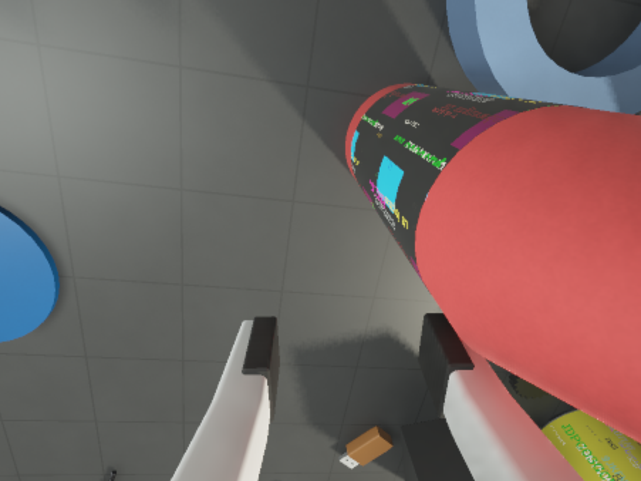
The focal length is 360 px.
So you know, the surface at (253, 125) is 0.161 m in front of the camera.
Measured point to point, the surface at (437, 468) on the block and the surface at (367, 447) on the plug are 0.047 m apart.
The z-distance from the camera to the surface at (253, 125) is 0.161 m.
